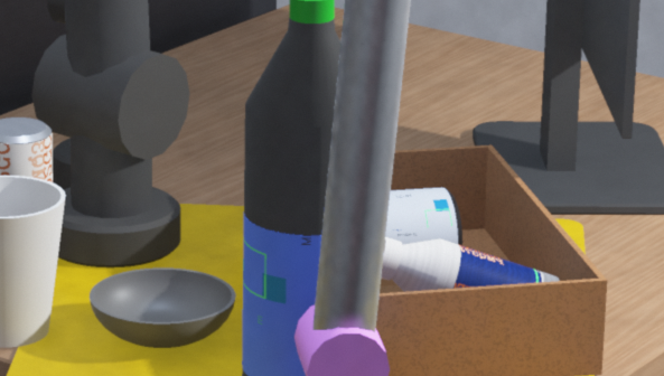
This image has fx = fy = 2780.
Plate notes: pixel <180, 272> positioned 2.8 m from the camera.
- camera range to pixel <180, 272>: 2.8 m.
